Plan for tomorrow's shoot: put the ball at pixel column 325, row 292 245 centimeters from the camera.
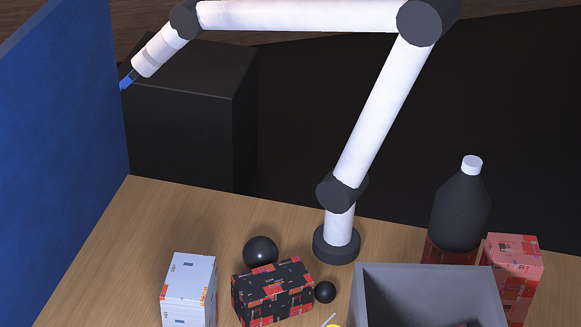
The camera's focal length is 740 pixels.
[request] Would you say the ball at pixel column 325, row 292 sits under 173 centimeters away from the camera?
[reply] Yep
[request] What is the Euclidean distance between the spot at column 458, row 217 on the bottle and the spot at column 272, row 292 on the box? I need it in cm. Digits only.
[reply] 32
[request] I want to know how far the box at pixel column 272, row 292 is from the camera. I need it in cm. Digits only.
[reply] 121
